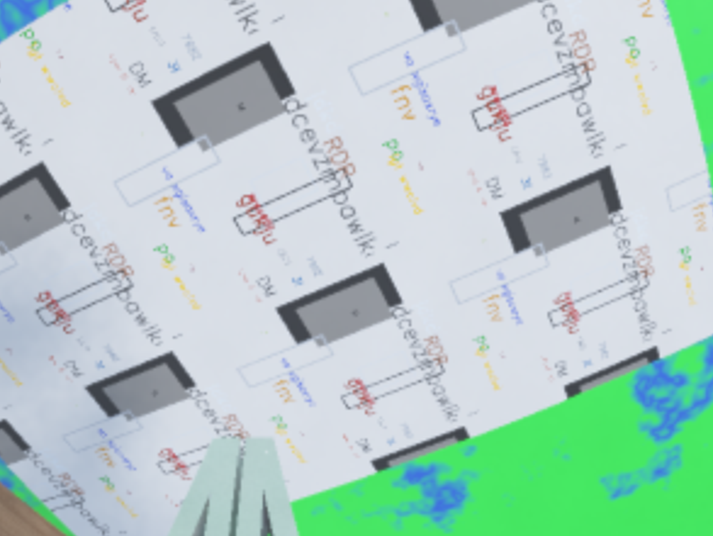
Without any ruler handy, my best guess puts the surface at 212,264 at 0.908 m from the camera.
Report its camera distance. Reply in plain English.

Estimated at 0.241 m.

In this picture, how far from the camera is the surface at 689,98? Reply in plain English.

0.222 m from the camera.

